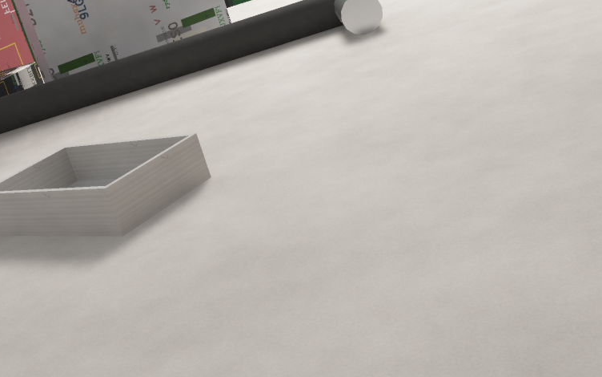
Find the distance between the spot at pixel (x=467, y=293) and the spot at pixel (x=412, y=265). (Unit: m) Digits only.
0.028
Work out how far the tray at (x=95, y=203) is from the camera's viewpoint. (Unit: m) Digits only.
0.394
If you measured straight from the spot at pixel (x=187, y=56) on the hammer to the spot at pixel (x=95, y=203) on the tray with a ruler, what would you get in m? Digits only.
0.297
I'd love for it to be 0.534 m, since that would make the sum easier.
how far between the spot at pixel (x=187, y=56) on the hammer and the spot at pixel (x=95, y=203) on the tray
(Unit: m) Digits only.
0.297
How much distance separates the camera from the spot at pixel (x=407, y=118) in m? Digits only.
0.431
